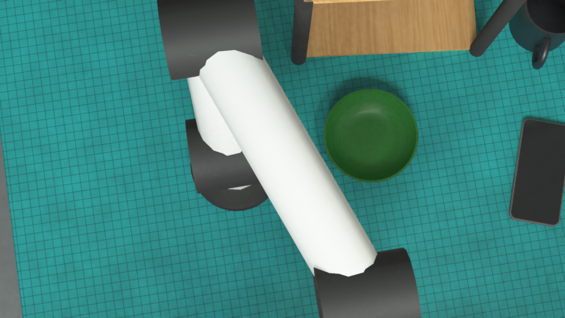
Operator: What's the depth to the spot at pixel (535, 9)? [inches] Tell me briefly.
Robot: Approximately 54.9 inches.
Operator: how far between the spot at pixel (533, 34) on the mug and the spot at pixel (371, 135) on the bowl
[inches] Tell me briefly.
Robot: 10.1 inches
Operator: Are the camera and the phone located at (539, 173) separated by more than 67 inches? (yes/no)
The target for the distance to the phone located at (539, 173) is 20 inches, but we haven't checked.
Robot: No.
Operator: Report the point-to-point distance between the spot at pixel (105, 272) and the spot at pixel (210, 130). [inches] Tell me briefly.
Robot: Straight line: 12.1 inches.
